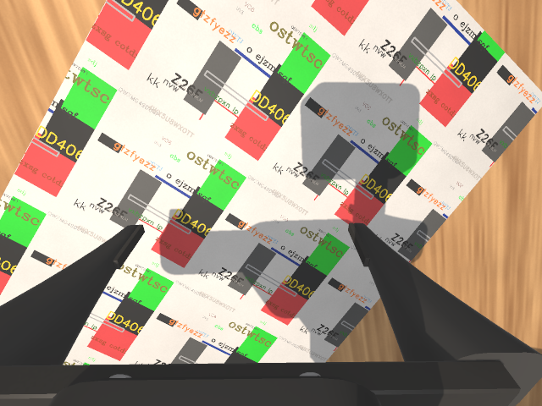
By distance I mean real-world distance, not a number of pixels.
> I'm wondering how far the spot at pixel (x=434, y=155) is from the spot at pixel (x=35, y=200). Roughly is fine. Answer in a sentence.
A straight line from the spot at pixel (x=35, y=200) to the spot at pixel (x=434, y=155) would be 21 cm long.
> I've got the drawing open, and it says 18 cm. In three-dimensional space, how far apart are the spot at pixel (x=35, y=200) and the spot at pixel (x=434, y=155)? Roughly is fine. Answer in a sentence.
Measured point to point, the spot at pixel (x=35, y=200) and the spot at pixel (x=434, y=155) are 18 cm apart.
